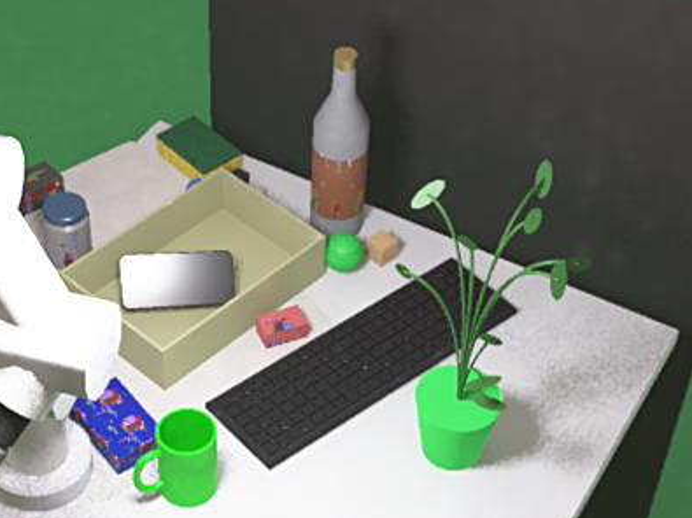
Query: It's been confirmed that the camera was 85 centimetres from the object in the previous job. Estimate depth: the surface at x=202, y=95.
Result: 391 centimetres
